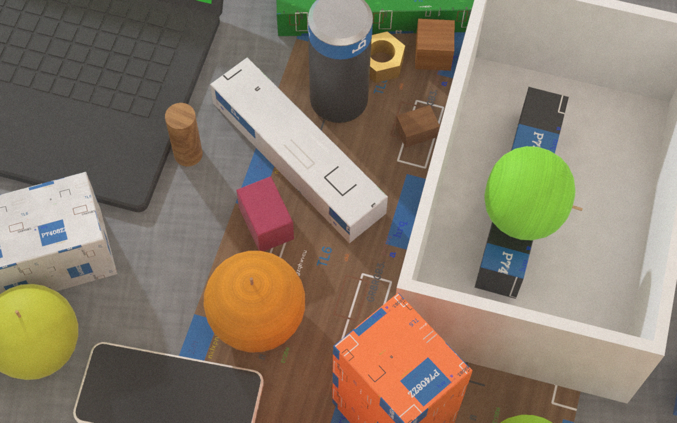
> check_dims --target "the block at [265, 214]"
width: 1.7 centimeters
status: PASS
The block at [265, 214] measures 1.7 centimeters across.
